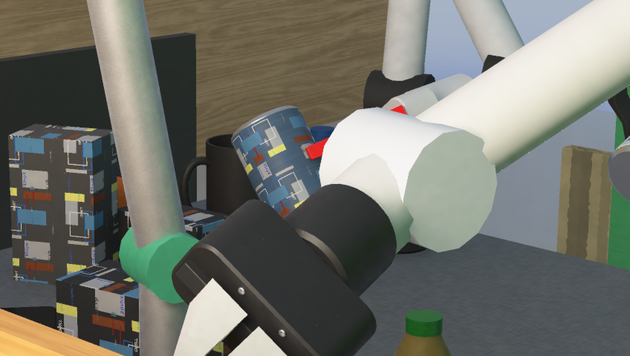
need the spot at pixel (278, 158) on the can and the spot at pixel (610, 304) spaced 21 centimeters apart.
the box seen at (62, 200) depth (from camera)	165 centimeters
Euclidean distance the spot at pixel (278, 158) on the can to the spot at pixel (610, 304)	41 centimeters
